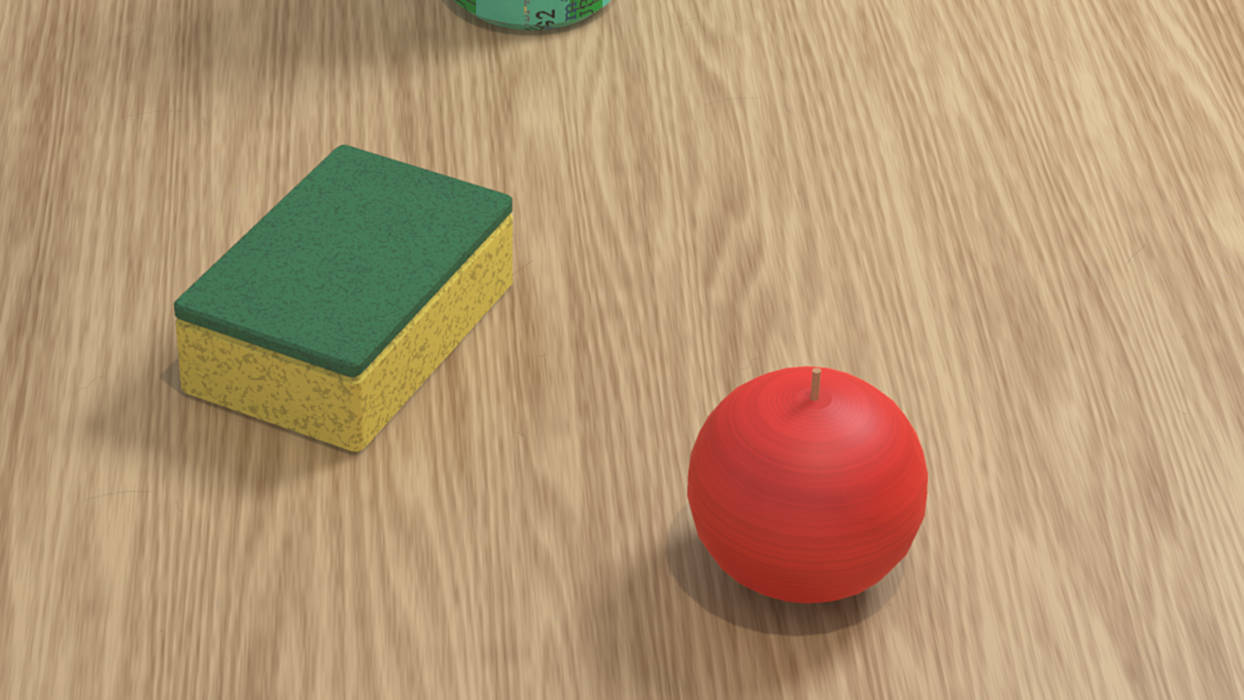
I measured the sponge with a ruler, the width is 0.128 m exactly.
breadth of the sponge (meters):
0.128
